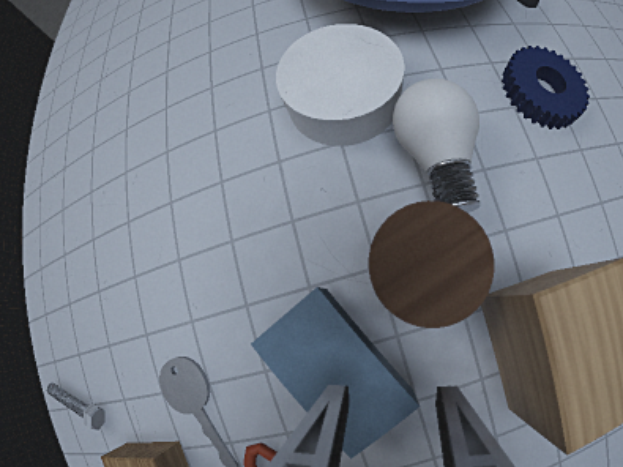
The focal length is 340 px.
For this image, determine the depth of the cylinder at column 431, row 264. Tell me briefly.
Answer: The depth of the cylinder at column 431, row 264 is 9.2 cm.
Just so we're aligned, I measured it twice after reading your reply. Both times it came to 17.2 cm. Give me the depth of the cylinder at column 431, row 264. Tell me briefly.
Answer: Along the camera's viewing axis, the cylinder at column 431, row 264 is 17.2 cm out.
